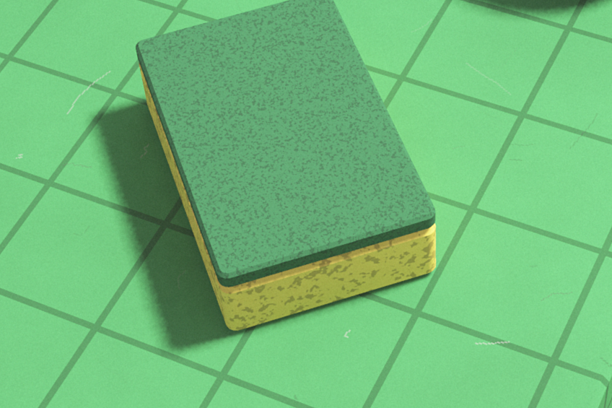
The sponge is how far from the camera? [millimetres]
about 453 millimeters

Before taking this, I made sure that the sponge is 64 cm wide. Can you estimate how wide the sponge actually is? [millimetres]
64 cm can't be right. It looks like about 64 millimeters.

